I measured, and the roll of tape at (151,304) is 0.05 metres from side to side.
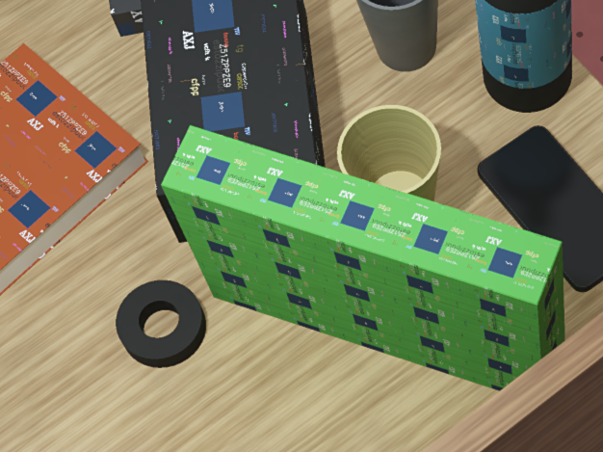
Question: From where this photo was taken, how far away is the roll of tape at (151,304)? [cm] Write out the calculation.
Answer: Physical size: about 5.0 cm (from the question)
Opposite edges: (122, 343), (200, 304)
Apparent size = sqrt((200 - 122)^2 + (343 - 304)^2) = 87 px
Focal length: about 1810 px
Distance from the camera = focal length * physical size / apparent size = 1810 * 5.0 / 87 = 104.0 cm
